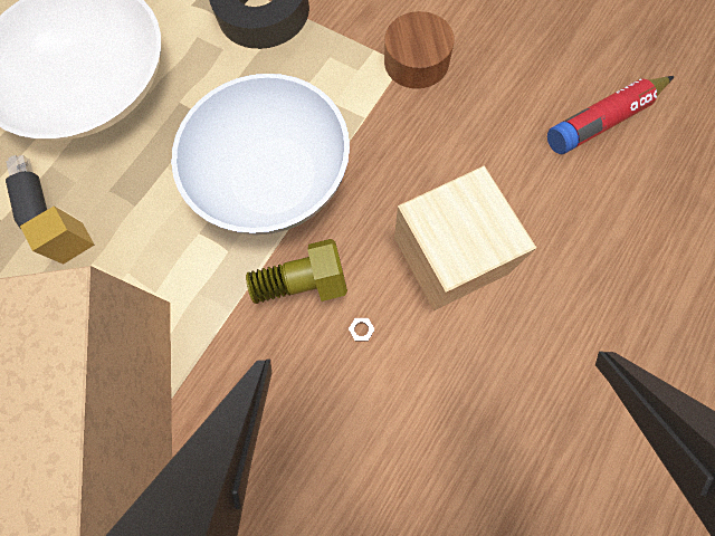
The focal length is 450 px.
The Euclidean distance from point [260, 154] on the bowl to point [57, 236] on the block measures 13 cm.
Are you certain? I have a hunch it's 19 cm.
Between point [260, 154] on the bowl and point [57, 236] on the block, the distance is 13 cm.
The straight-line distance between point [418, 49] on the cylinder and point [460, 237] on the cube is 14.6 cm.
